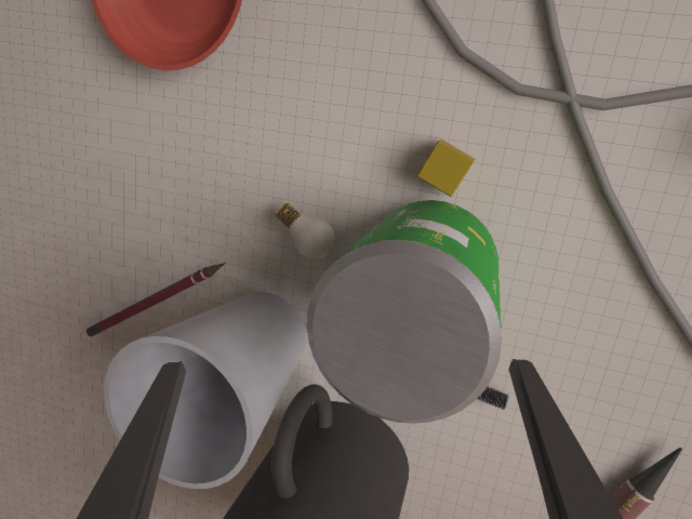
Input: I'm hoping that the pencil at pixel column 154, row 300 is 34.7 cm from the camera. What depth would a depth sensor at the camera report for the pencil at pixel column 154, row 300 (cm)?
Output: Measured from the camera, the pencil at pixel column 154, row 300 is 33.7 cm away.
